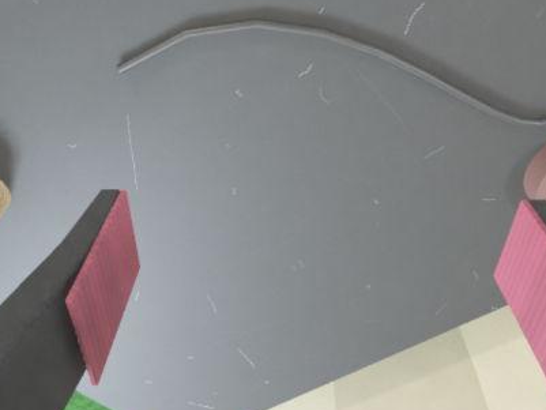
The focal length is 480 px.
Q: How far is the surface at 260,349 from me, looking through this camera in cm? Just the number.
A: 43.7
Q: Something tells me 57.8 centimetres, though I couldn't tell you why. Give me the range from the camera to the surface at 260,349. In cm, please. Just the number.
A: 43.7
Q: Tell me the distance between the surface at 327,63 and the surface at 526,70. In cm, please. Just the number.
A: 11.3
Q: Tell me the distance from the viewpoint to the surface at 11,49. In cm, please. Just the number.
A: 27.4
